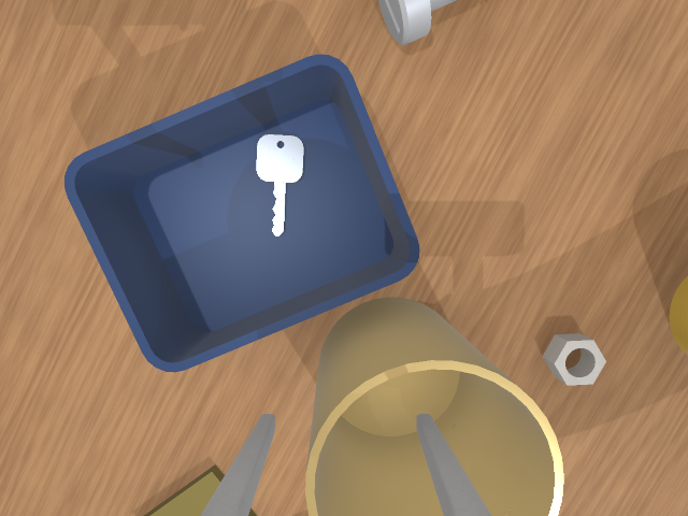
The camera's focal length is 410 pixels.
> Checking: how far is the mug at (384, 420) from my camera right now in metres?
The depth is 0.242 meters.
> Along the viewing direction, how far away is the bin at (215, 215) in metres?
About 0.23 meters from the camera.
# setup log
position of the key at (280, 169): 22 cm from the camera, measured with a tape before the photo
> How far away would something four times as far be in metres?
That would be 0.88 meters.
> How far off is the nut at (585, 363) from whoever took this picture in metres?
The camera is 0.234 meters from the nut at (585, 363).
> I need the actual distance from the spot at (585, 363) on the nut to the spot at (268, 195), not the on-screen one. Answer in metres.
I get 0.202 meters.
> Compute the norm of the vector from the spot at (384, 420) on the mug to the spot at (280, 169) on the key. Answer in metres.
Straight line: 0.153 meters.
